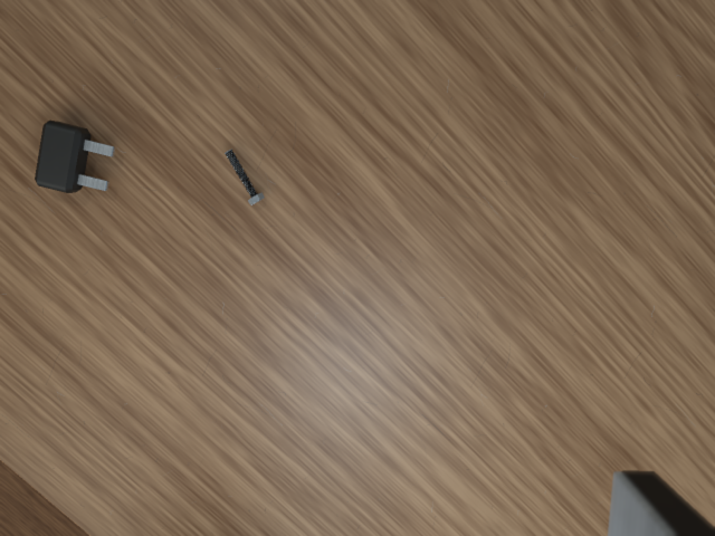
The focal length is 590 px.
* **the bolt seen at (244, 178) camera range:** 37.9 cm
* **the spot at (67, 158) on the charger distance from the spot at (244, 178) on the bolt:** 10.7 cm
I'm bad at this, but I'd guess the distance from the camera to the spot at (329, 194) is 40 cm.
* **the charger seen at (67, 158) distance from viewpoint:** 36.2 cm
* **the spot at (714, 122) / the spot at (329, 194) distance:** 25.6 cm
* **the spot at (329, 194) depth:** 38.8 cm
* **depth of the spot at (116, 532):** 42.7 cm
